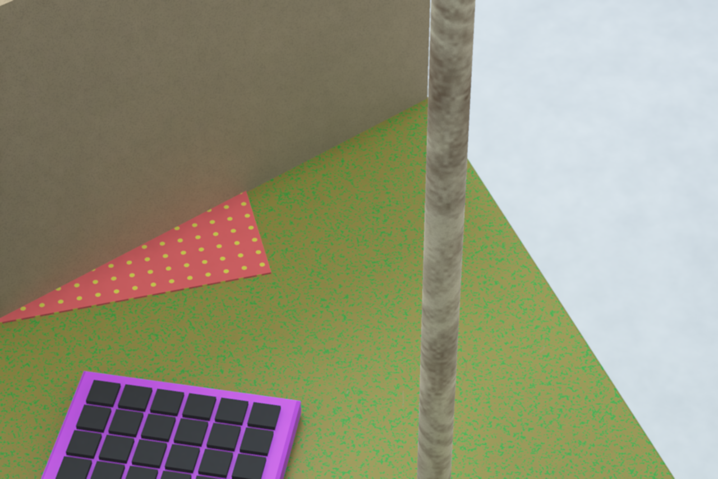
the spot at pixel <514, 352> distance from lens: 1.024 m.
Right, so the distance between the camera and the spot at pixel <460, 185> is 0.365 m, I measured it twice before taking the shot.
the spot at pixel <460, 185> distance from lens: 0.365 m.
